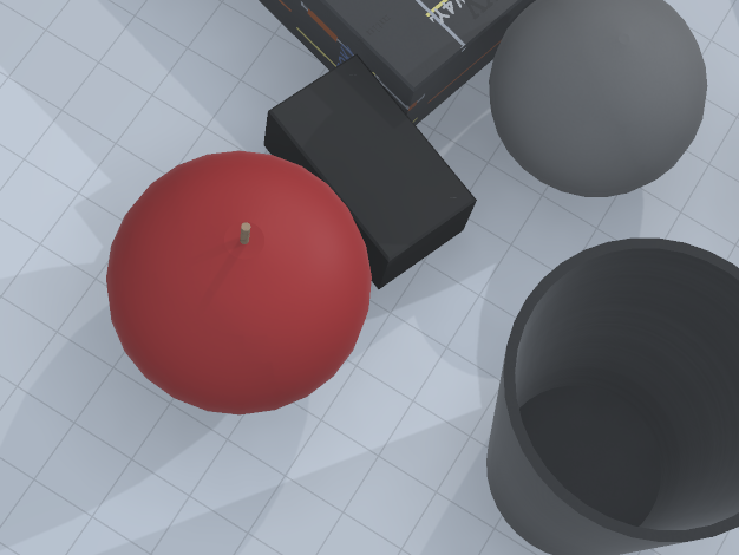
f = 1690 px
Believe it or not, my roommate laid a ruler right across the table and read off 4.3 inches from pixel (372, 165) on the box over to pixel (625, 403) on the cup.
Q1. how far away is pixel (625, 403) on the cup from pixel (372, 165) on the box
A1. 4.3 inches

